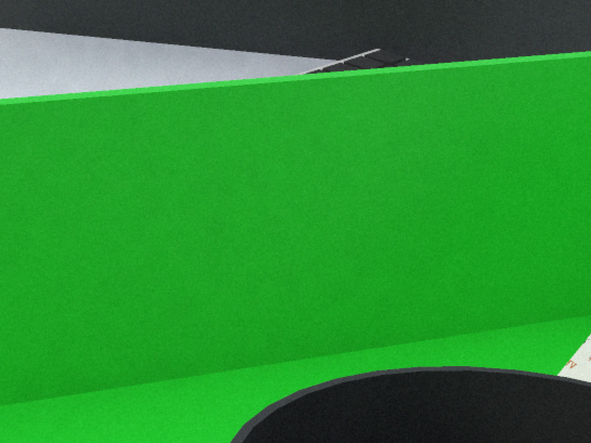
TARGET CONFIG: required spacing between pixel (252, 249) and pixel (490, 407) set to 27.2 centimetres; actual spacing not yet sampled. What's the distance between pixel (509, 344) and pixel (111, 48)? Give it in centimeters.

39.1 centimetres

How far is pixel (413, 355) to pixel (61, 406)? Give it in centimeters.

Around 15.3 centimetres, point to point.

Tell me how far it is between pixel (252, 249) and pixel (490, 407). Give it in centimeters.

Looks like 20.1 centimetres.

